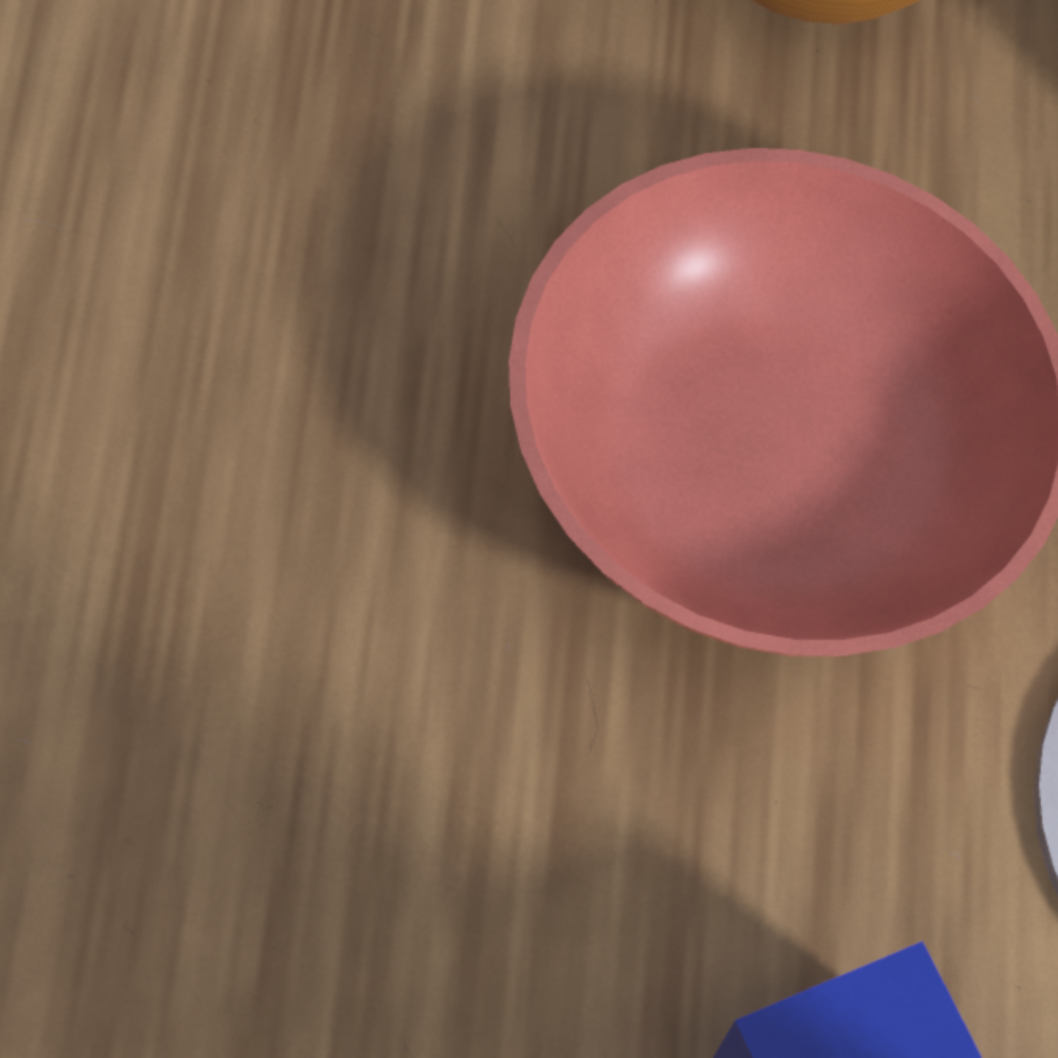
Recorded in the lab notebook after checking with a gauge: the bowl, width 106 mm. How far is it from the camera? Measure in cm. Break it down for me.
True size ≈ 10.6 cm (as stated)
Opposite edges: (595, 204), (990, 599)
Size in the image = √((990 − 595)² + (599 − 204)²) = 559 px
Focal length ≈ 2950 px
Distance = focal length × true size / size in the image = 2950 × 10.6 / 559 = 55.9 cm
